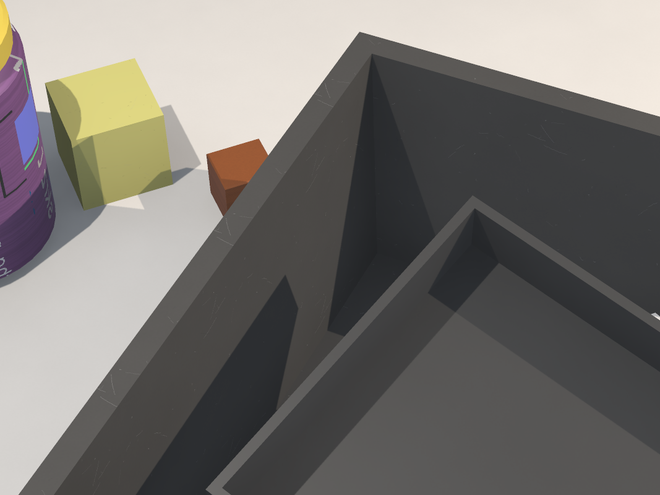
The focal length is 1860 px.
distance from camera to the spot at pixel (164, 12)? That's 975 mm.
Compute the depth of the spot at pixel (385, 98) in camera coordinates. 773 mm, roughly.
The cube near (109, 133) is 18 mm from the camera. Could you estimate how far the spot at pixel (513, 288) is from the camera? Roughly 713 mm from the viewpoint.
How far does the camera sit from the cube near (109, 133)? Roughly 847 mm. The 18 mm figure must have the wrong number or unit.
